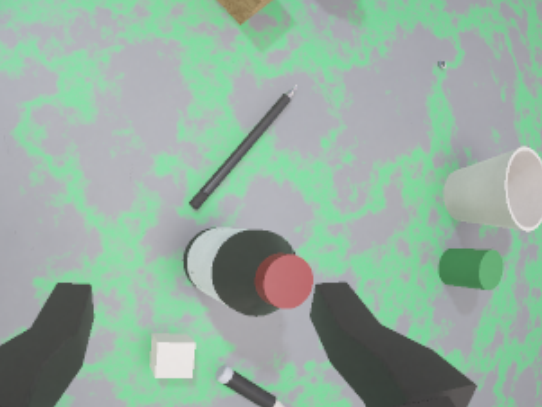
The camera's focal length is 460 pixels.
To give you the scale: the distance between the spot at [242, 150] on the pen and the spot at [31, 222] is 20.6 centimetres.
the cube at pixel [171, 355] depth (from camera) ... 37.3 centimetres
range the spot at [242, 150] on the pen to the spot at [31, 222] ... 20.6 centimetres
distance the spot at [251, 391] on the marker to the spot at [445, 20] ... 52.4 centimetres
